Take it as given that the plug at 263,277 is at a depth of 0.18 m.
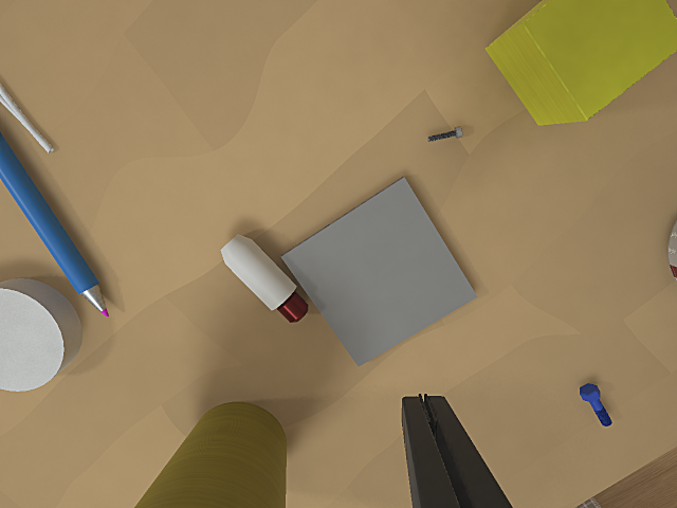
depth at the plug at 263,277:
0.18 m
